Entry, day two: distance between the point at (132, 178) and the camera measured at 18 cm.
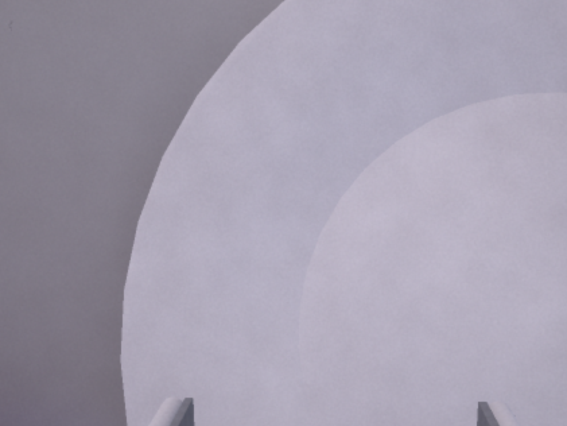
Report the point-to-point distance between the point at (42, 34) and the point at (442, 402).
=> 16.4 cm
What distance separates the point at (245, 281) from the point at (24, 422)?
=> 8.5 cm
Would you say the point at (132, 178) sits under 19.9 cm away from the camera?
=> Yep
